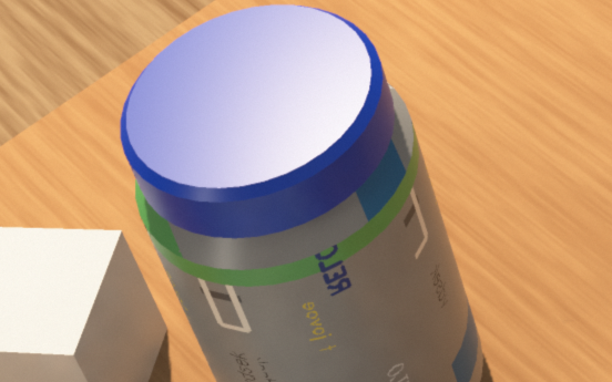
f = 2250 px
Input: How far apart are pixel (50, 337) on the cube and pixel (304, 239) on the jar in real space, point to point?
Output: Roughly 9 centimetres.
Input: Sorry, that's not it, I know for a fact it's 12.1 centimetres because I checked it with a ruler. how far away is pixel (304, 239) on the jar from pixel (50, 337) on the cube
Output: 12.1 centimetres.
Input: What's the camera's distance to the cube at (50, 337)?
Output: Roughly 69.5 centimetres.
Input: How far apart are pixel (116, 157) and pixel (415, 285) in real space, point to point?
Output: Roughly 20.6 centimetres.
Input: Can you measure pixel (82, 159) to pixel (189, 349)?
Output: Roughly 10.7 centimetres.
